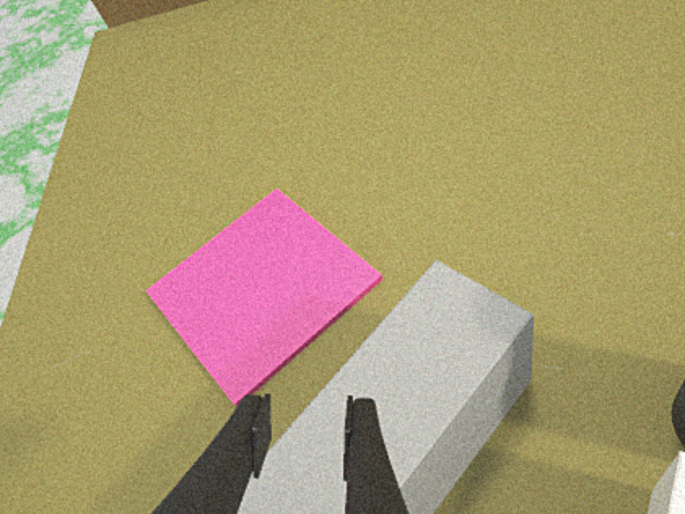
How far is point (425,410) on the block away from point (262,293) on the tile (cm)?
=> ~14.6 centimeters
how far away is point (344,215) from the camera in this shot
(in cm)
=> ~35.1 centimeters
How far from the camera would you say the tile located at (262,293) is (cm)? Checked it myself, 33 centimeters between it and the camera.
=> 33 centimeters
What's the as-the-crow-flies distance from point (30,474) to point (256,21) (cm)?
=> ~38.9 centimeters
